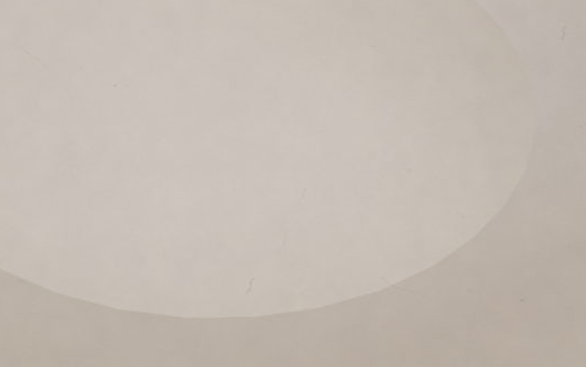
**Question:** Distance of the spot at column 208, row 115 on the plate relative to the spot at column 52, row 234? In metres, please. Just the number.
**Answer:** 0.036

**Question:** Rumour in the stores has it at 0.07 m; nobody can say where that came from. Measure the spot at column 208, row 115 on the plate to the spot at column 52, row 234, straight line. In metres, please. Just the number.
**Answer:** 0.036

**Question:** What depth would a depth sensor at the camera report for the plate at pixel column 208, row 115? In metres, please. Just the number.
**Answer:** 0.227

